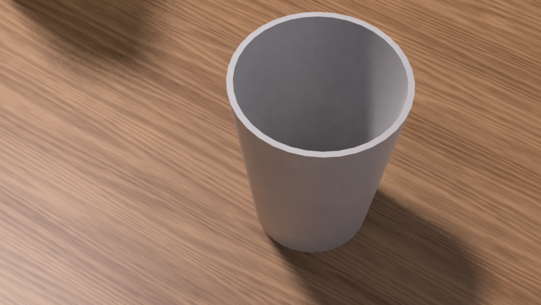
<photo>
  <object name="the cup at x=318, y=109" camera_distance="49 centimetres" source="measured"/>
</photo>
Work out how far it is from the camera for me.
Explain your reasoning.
Depth = 49.0 cm (your figure)
There's nothing to calculate: the depth is 49.0 cm.
